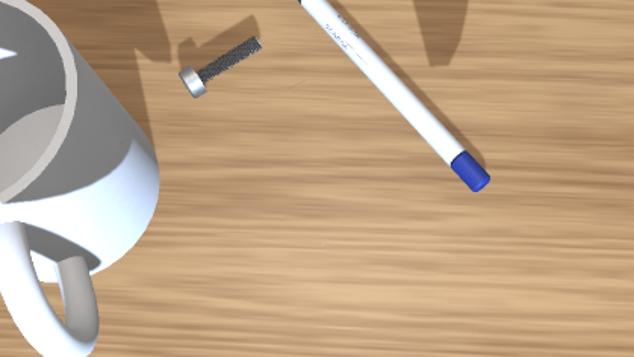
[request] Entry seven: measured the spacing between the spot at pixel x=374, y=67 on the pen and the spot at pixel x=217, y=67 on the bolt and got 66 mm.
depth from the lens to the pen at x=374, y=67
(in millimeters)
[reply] approx. 315 mm
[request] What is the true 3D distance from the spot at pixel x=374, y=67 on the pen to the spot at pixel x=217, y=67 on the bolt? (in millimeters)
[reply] 66 mm
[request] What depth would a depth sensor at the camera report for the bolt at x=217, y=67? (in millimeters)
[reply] approx. 323 mm
